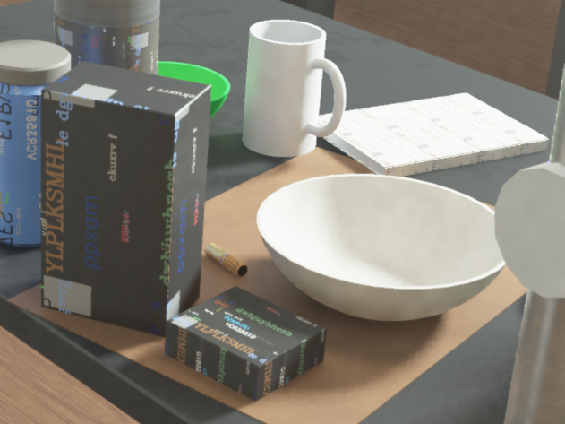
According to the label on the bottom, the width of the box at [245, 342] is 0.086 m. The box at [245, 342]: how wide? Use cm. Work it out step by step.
Actual size = 8.6 cm (your figure)
There's nothing to calculate: the width is 8.6 cm.
